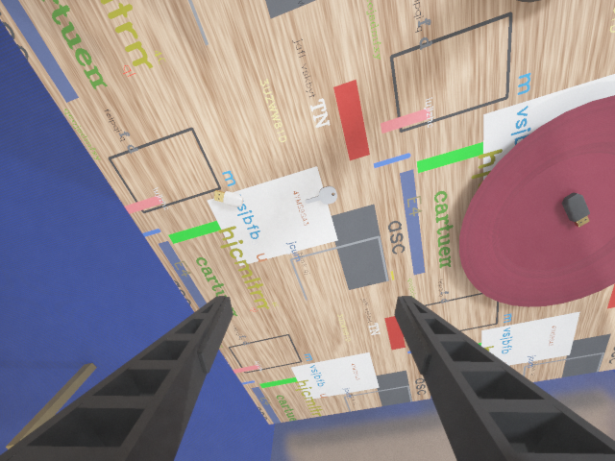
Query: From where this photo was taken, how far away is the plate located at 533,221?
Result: 28.6 cm
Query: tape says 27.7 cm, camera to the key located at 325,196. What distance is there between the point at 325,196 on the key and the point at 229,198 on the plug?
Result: 11.6 cm
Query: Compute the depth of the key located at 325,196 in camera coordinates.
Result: 27.7 cm
